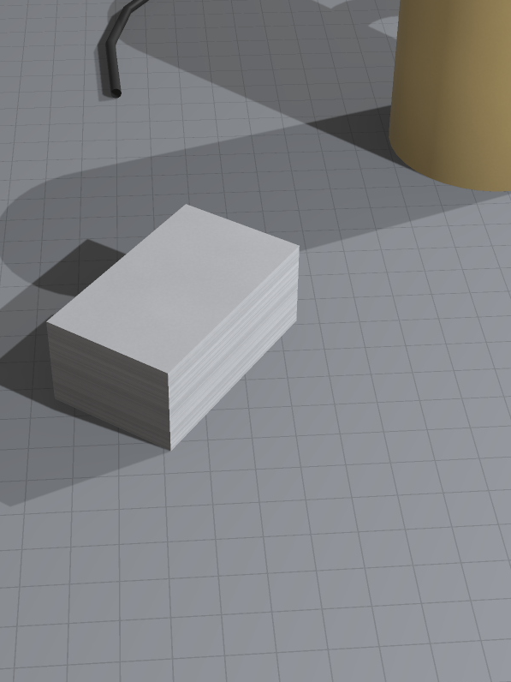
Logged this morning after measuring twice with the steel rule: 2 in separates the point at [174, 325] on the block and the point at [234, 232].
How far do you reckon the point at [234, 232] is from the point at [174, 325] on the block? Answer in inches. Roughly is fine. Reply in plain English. The answer is 2 in.
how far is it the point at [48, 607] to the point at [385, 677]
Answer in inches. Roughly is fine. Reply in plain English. 4 in
